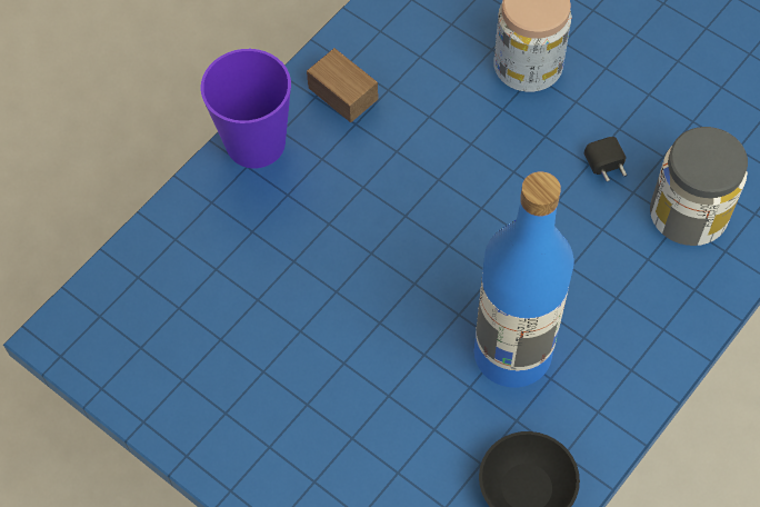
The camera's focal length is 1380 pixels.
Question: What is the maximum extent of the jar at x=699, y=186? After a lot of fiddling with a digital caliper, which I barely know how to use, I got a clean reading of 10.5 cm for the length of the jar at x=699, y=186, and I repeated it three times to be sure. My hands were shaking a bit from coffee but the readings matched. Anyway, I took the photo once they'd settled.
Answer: 10.5 cm.

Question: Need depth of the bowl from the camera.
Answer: ~113.1 cm.

